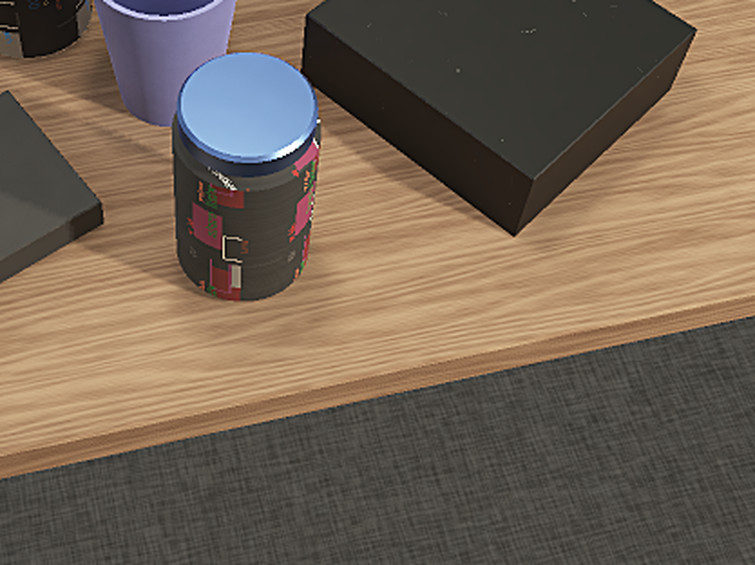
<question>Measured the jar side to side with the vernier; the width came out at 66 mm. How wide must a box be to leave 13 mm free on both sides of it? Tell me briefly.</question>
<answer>It works out to 92 mm.</answer>
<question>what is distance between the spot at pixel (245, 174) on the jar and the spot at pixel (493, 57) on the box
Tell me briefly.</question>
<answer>I get 193 mm.</answer>
